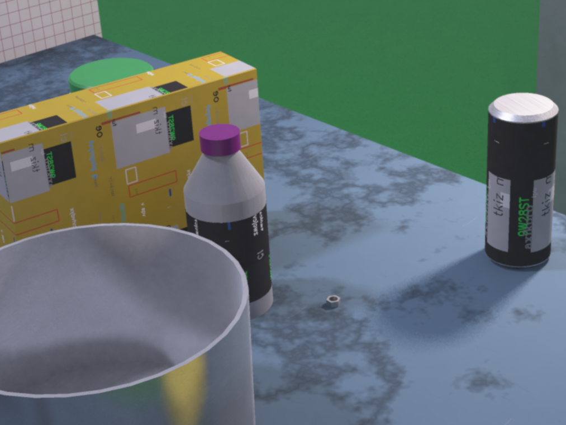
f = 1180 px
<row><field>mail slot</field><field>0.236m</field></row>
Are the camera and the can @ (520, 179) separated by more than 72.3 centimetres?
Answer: yes
